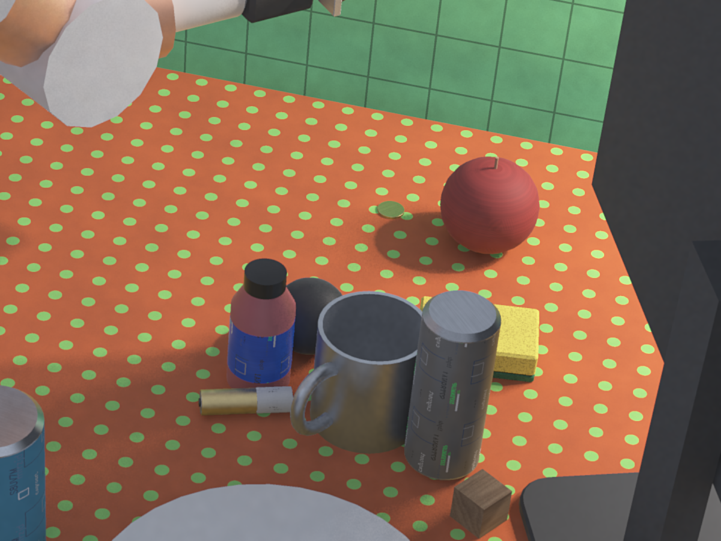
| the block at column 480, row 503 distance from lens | 1.42 m. |
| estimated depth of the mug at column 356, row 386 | 1.45 m. |
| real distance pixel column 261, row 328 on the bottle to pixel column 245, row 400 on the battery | 0.06 m. |
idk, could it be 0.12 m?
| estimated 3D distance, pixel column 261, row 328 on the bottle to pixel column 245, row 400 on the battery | 0.06 m. |
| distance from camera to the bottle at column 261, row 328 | 1.48 m. |
